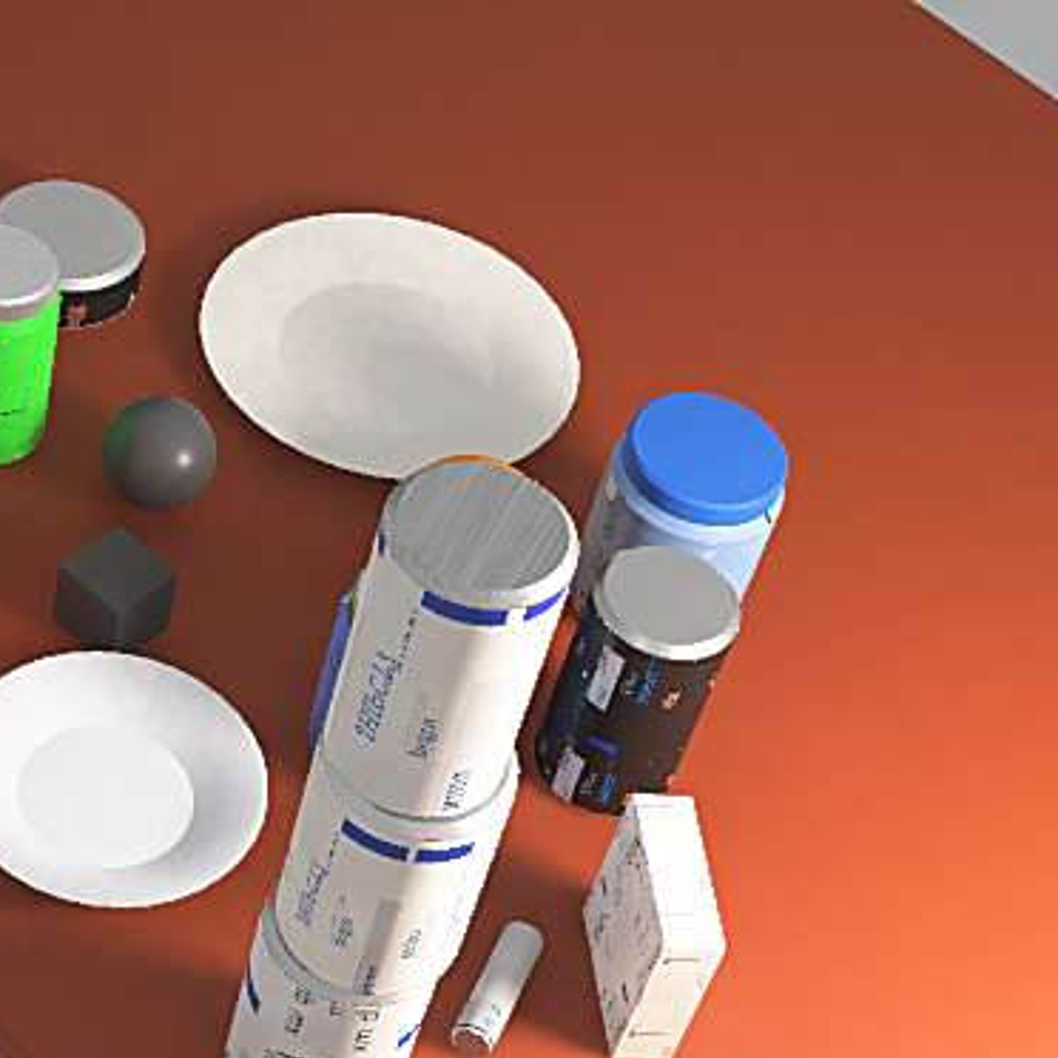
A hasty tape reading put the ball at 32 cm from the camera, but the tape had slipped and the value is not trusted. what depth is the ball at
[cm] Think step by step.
Physical size ~ 5.4 cm
Endpoints: (103, 453), (214, 453)
Size in the image = 214 - 103 = 111 px
Focal length ~ 2760 px
Depth = focal length * physical size / size in the image = 2760 * 5.4 / 111 = 134.3 cm
